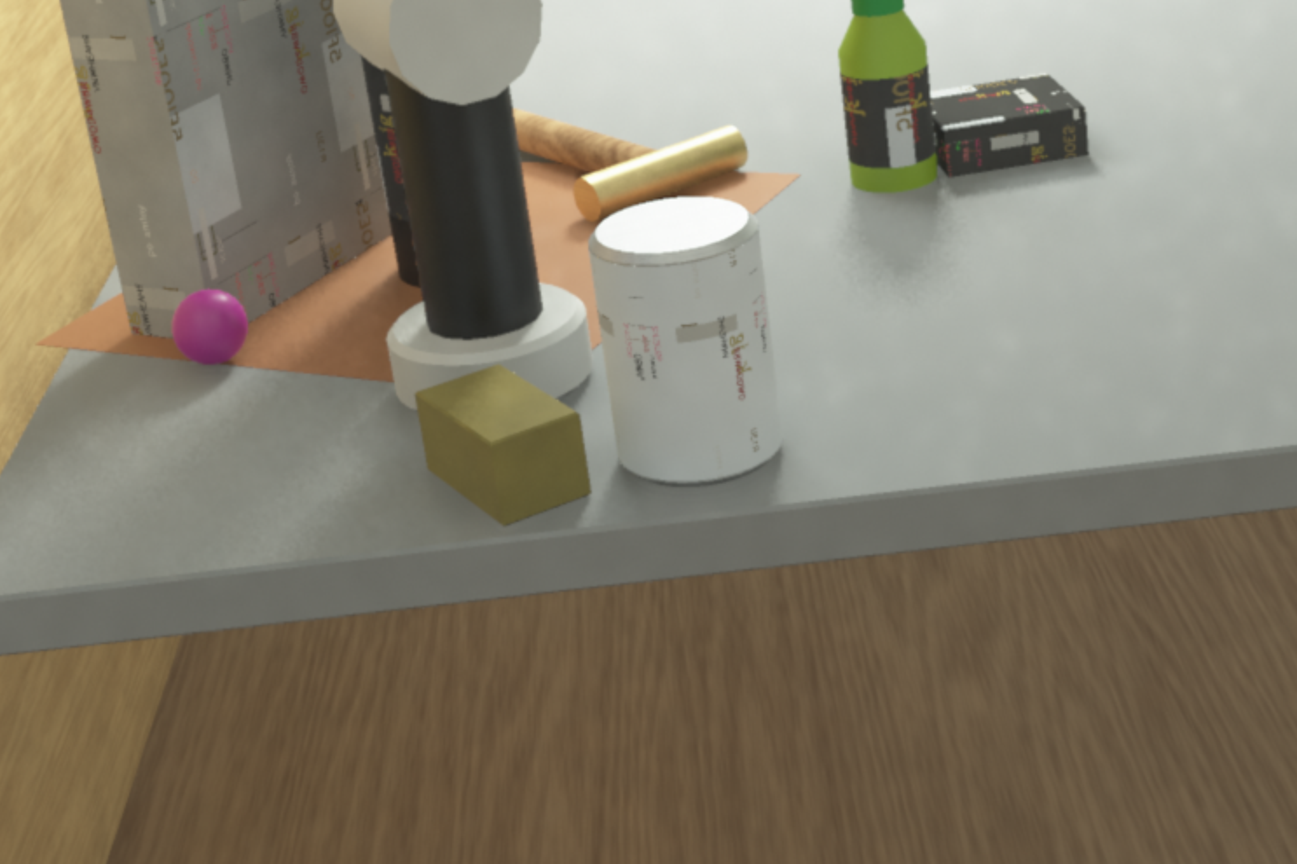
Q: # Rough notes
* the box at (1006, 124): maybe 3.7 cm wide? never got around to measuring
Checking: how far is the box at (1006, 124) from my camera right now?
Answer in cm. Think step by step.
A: Physical size ≈ 8.7 cm
Opposite edges: (934, 135), (1084, 111)
Apparent size = √((1084 − 934)² + (135 − 111)²) = 152 px
Focal length ≈ 2300 px
Depth = focal length × physical size / apparent size = 2300 × 8.7 / 152 = 131.6 cm
